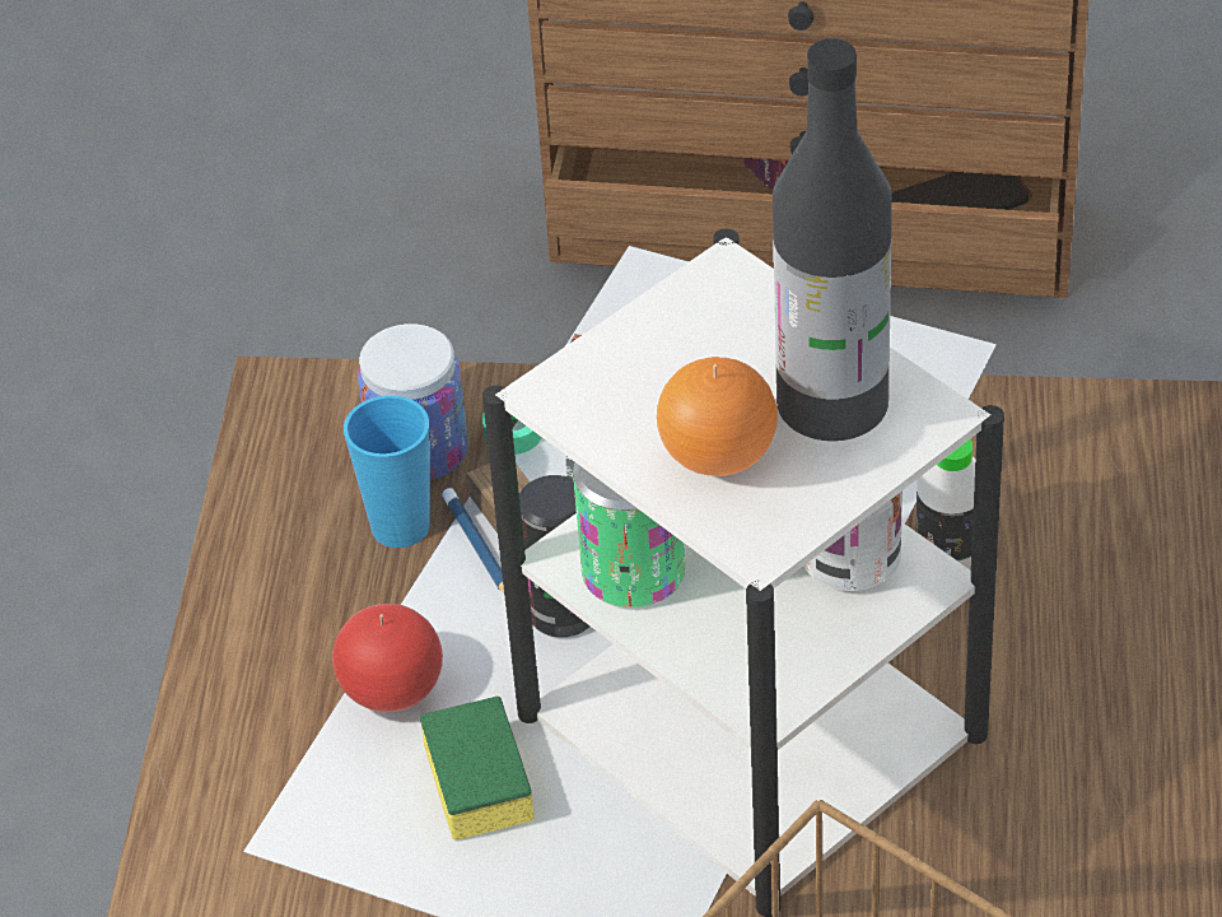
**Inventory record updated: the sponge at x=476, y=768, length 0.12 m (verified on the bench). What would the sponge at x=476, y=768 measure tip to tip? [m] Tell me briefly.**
Based on your figure, 0.12 m.

